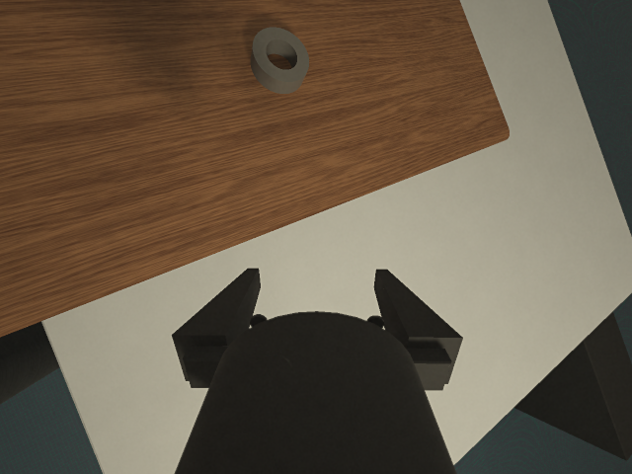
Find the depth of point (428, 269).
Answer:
The depth at point (428, 269) is 317 millimeters.
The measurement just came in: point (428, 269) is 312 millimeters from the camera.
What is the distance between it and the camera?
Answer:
The distance between the lens and point (428, 269) is 312 millimeters.
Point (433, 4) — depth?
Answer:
The camera is separated from point (433, 4) by 367 millimeters.
